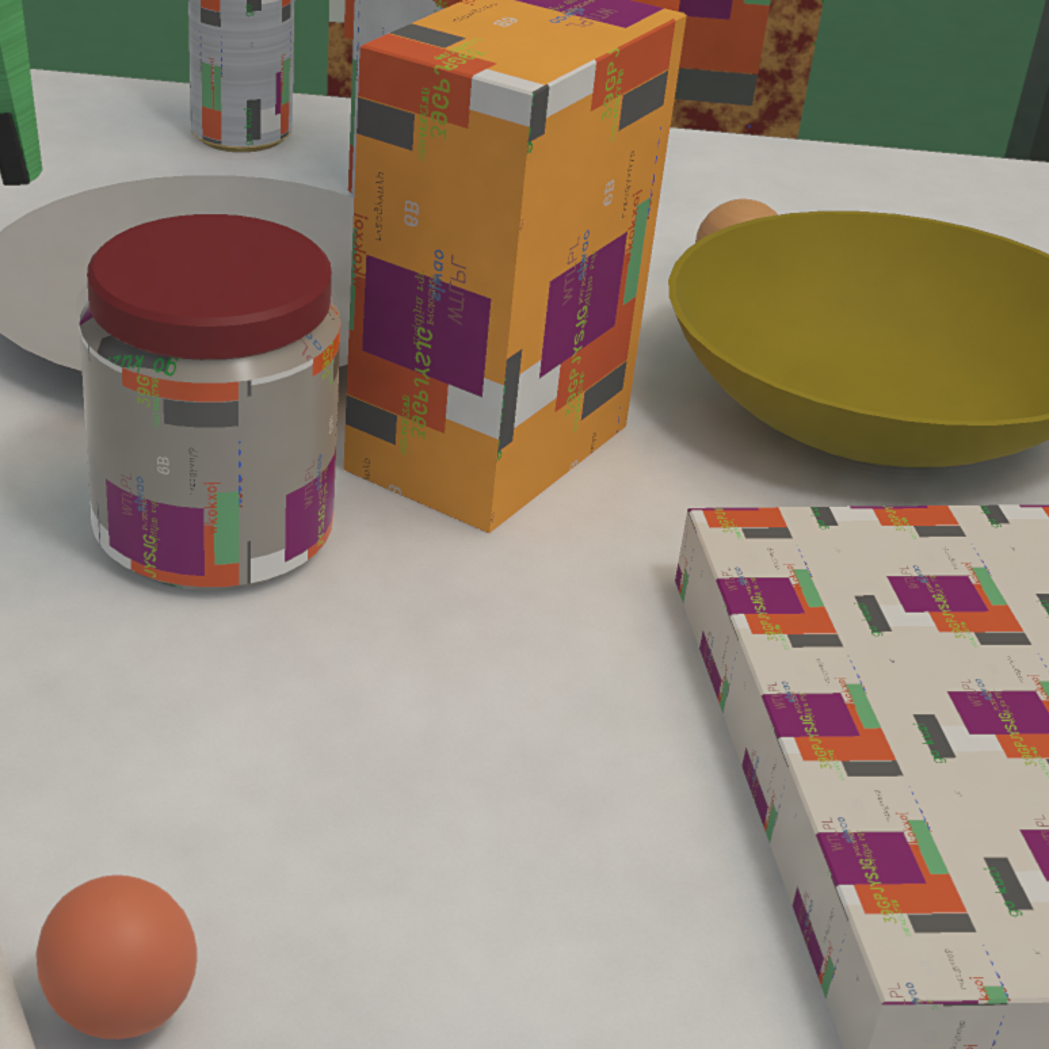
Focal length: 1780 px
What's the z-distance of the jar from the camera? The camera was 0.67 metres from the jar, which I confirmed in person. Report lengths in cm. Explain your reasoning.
Distance = 67.0 cm (from the question)
Answer: 67.0 cm
